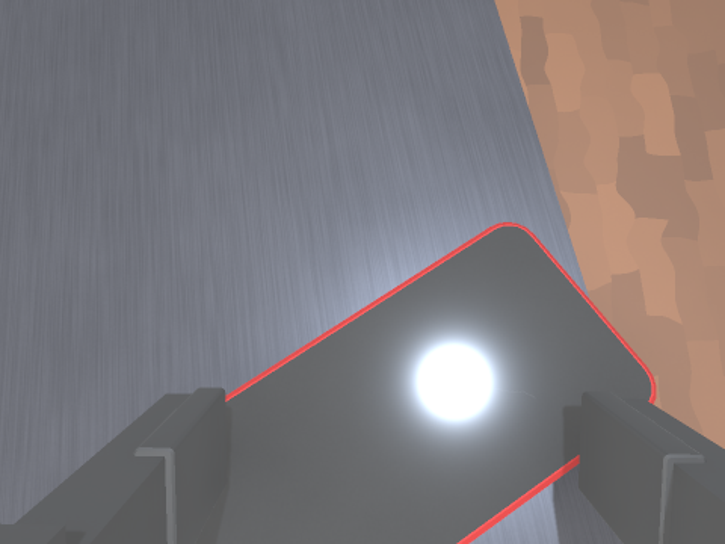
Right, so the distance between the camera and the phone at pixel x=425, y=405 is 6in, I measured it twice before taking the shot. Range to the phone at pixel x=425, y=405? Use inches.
6in
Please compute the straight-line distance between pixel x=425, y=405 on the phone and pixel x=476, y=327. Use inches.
1in
